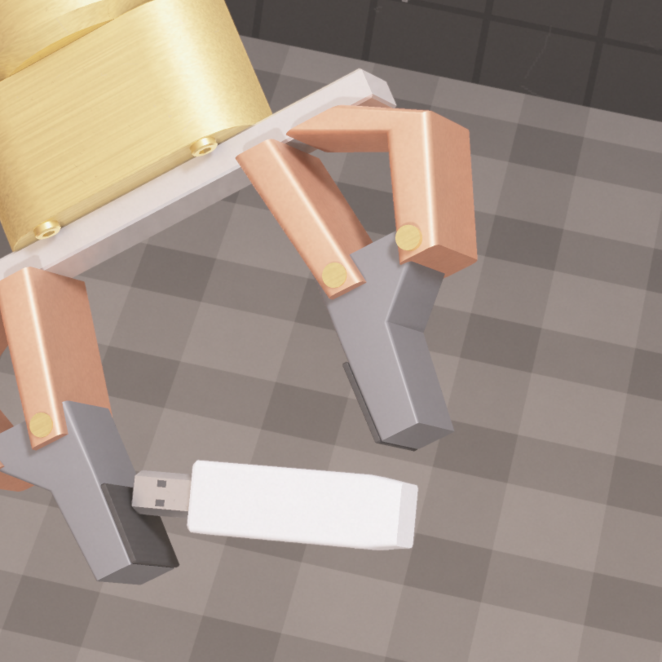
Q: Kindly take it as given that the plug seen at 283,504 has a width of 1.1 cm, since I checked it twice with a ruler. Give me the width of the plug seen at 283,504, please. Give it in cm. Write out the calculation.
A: Real span ≈ 1.1 cm (your figure)
So the width is 1.1 cm.
